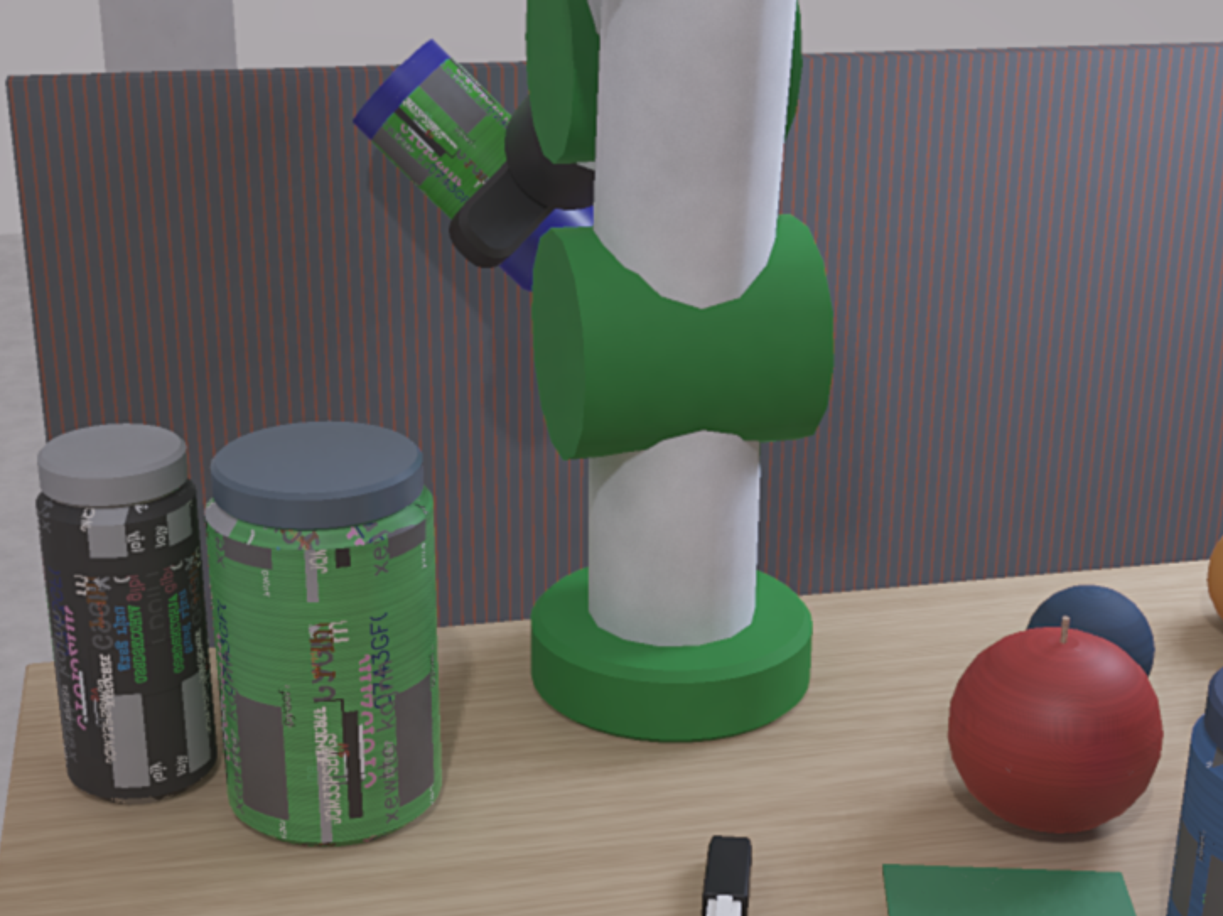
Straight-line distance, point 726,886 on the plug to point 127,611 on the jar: 25 cm.
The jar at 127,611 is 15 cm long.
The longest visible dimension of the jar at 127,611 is 15 cm.
